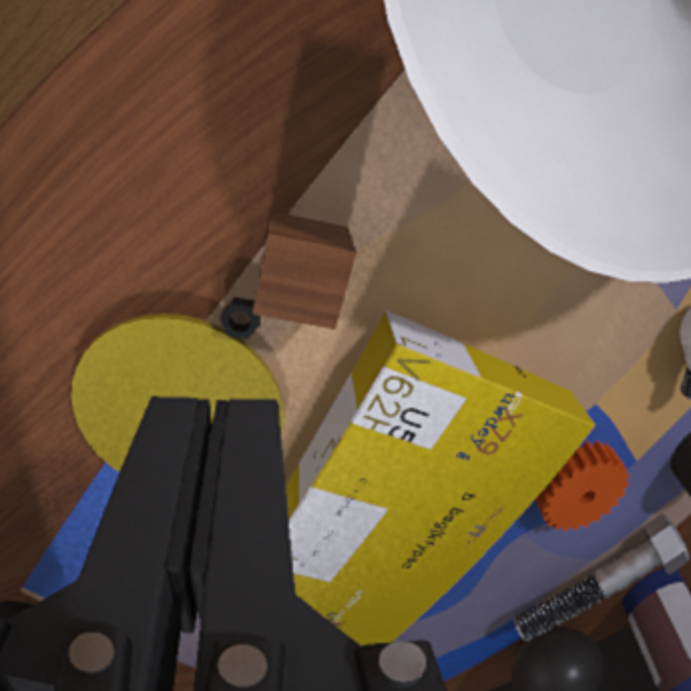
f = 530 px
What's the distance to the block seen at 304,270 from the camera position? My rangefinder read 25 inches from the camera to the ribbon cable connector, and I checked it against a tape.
Along the camera's viewing axis, the block seen at 304,270 is 6.2 inches out.
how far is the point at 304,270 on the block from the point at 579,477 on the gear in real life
Between the point at 579,477 on the gear and the point at 304,270 on the block, the distance is 6.5 inches.
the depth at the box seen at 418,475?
In camera coordinates, the box seen at 418,475 has a depth of 7.9 inches.
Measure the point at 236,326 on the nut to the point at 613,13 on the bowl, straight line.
As the crow flies, the point at 236,326 on the nut to the point at 613,13 on the bowl is 7 inches.
